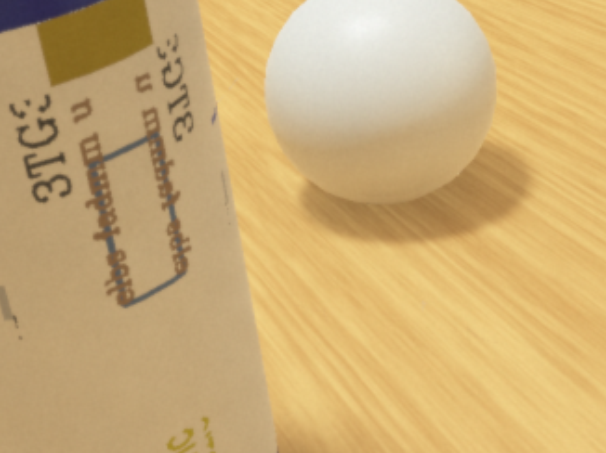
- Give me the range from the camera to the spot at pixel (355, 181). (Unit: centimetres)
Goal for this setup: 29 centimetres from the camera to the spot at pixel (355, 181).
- about 27.2 centimetres
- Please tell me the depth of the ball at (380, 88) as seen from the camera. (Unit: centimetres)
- about 25.8 centimetres
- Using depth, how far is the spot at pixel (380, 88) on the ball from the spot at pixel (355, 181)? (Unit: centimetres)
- about 2.5 centimetres
